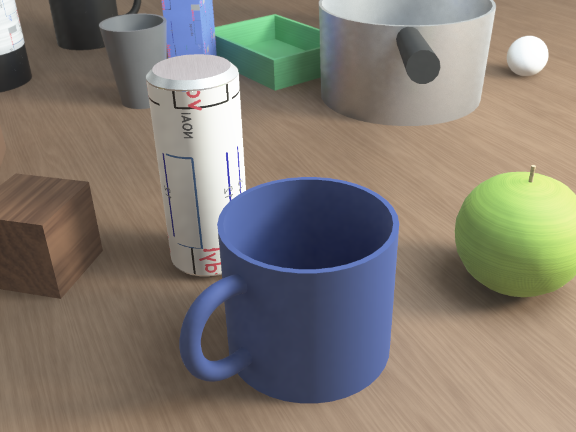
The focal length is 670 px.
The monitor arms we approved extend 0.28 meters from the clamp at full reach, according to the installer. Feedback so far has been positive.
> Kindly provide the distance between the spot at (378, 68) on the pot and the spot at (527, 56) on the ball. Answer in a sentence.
It's about 0.205 meters.
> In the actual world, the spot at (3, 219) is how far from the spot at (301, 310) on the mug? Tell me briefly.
Somewhere around 0.2 meters.
